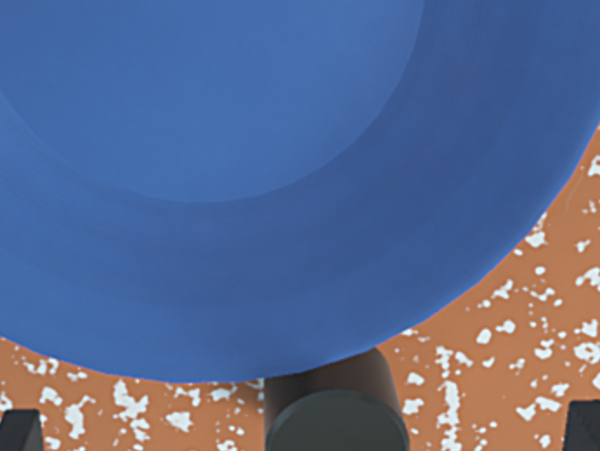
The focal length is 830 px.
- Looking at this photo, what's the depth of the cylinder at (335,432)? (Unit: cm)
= 20.4
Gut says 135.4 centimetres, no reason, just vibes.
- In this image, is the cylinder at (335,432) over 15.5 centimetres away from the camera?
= Yes.
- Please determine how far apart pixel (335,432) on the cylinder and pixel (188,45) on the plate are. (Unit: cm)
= 9.9
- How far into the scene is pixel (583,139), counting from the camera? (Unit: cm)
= 18.5
